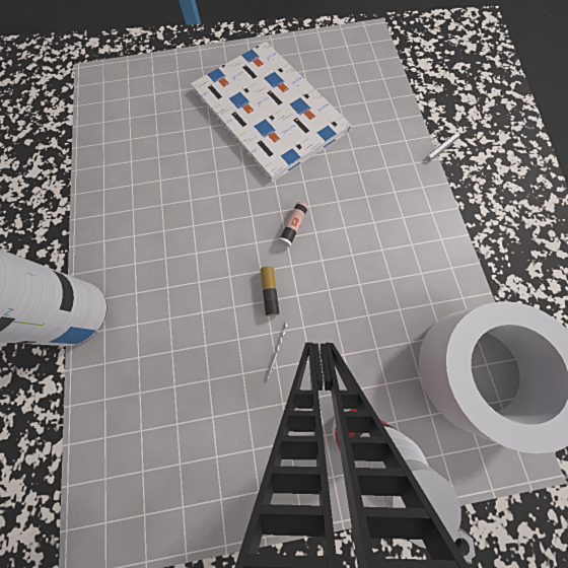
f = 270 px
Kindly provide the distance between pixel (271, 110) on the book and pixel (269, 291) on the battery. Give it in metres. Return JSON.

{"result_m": 0.231}

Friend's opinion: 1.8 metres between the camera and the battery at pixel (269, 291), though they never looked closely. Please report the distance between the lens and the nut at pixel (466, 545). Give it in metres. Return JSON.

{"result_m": 0.224}

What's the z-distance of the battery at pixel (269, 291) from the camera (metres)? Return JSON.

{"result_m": 0.273}

